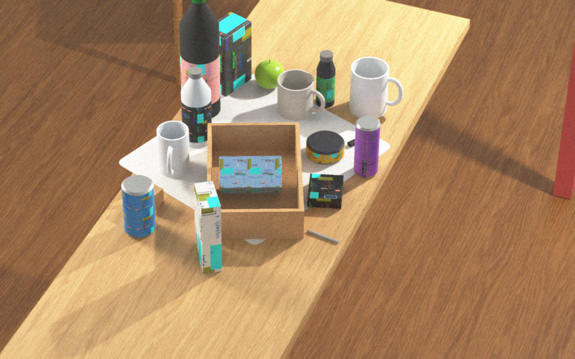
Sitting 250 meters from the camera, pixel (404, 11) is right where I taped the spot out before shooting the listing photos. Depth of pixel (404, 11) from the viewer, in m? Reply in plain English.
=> About 4.31 meters, going by the photo. Is 250 meters a typo?
